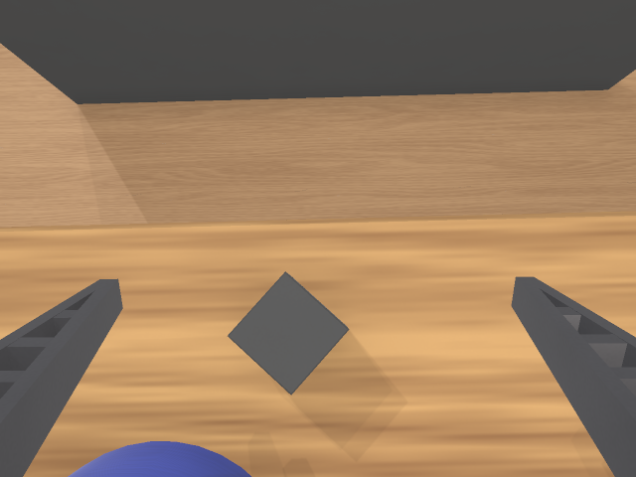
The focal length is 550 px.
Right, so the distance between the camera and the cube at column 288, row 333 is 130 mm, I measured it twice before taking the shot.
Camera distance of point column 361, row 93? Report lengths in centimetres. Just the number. 66.3
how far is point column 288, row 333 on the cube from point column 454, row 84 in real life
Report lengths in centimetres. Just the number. 57.5
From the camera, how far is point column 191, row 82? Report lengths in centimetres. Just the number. 61.7
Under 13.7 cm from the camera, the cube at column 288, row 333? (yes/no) Yes
